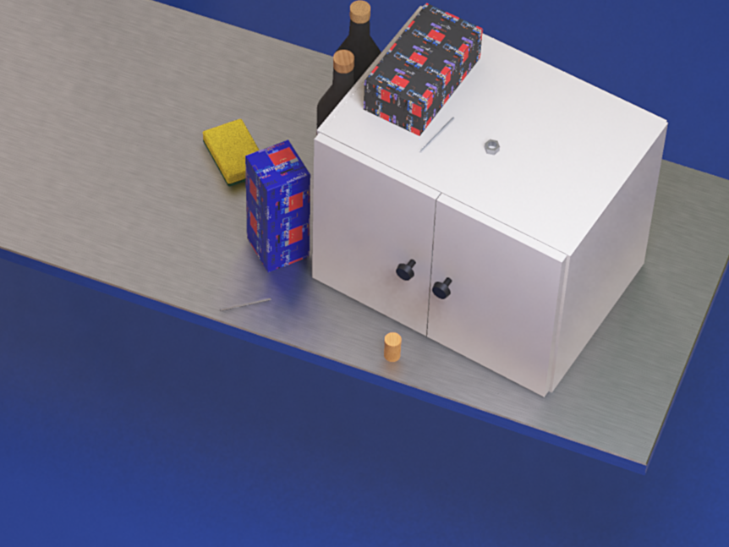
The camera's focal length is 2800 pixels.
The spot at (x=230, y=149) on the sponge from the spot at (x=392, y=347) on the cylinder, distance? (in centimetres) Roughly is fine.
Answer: Approximately 45cm.
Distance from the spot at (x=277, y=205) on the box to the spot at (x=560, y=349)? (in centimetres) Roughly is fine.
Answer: Approximately 46cm.
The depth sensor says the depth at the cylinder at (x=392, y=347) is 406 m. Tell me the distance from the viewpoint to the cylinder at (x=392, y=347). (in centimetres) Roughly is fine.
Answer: It looks closer to 406cm, so I'd double-check that 406 m.
